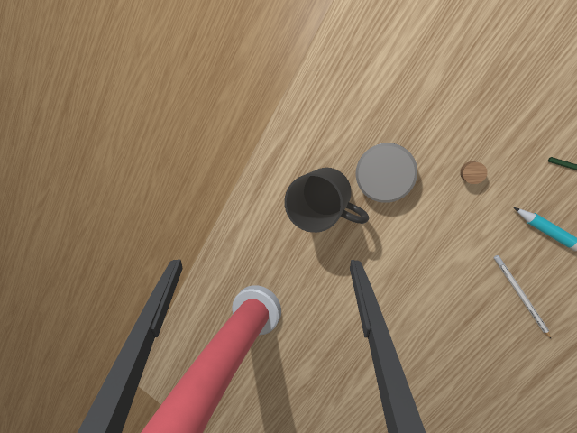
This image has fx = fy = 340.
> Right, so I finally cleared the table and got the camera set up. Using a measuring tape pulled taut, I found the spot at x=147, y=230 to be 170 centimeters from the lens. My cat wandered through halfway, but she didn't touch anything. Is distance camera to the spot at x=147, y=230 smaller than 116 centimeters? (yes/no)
no
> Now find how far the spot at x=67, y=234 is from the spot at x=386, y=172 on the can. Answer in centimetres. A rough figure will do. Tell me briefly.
189 centimeters
